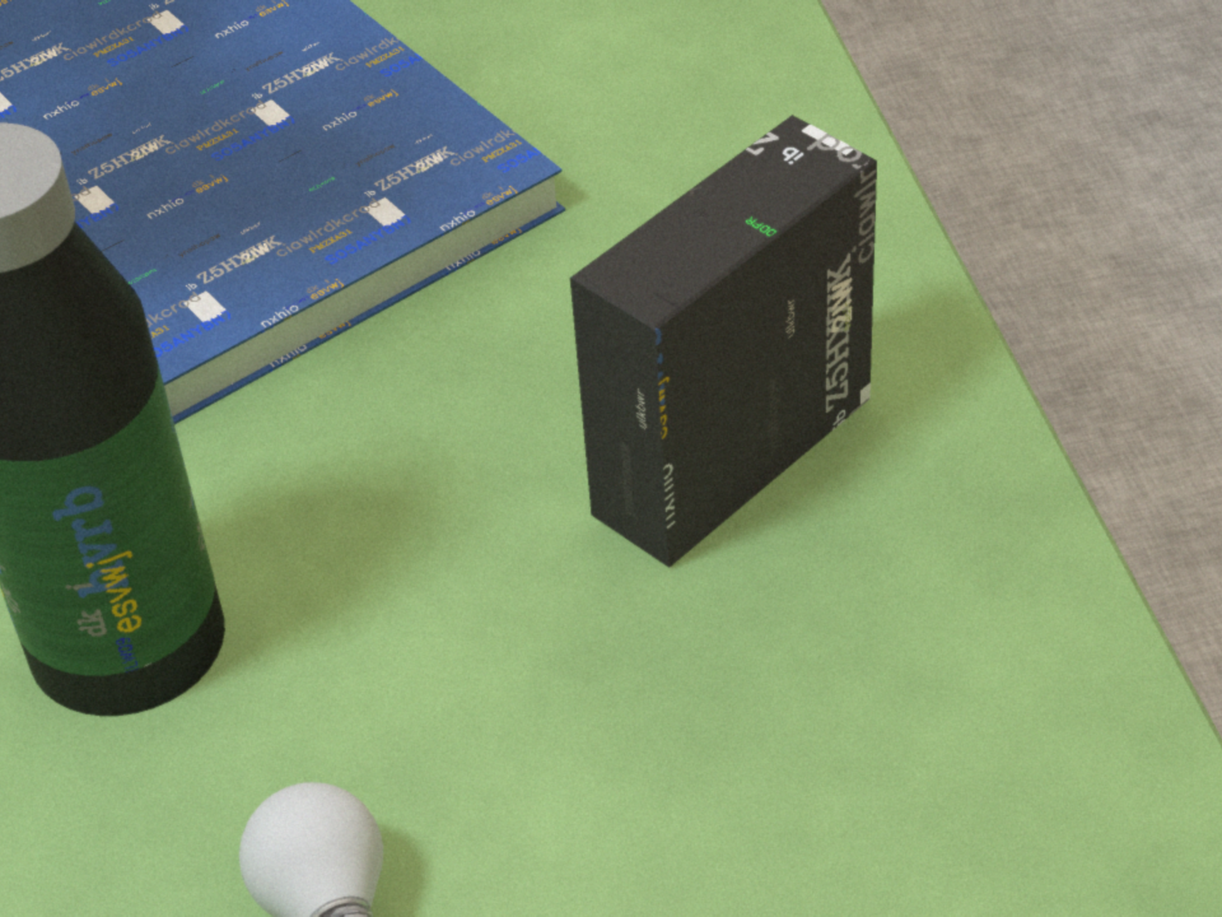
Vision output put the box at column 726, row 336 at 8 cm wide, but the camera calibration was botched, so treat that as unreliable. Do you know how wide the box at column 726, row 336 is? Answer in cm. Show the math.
Distance from the camera ≈ 58.3 cm
Edges: (585, 451), (875, 207)
Apparent size = √((875 - 585)² + (451 - 207)²) = 379 px
Focal length ≈ 2470 px
Physical size = distance from the camera · apparent size / focal length = 58.3 · 379 / 2470 = 8.9 cm
